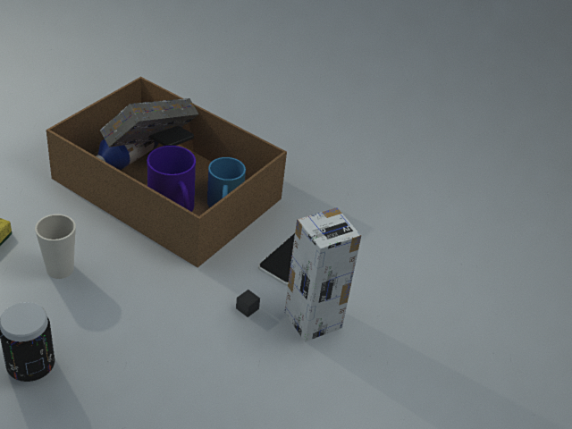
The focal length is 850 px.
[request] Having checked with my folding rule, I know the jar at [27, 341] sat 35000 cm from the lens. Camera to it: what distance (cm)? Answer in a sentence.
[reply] 35000 cm can't be right. It looks like about 127 cm.
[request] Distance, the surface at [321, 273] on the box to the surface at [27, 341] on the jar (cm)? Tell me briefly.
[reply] Just about 46 cm.
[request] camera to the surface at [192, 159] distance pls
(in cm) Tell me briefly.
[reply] Somewhere near 161 cm.
